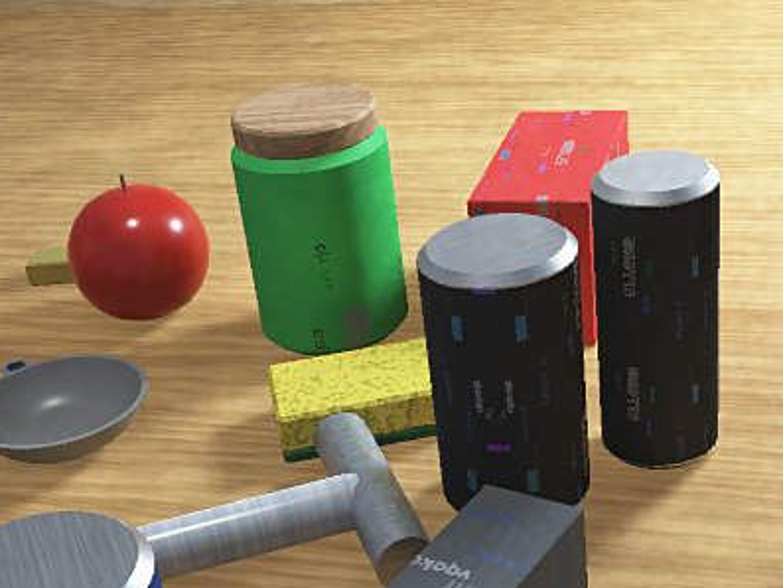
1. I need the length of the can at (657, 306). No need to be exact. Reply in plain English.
I'd say 5 in.
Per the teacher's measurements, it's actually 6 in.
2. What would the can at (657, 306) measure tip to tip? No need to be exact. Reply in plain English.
You said it's 6 in.
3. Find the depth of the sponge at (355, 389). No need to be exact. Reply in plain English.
30 in.
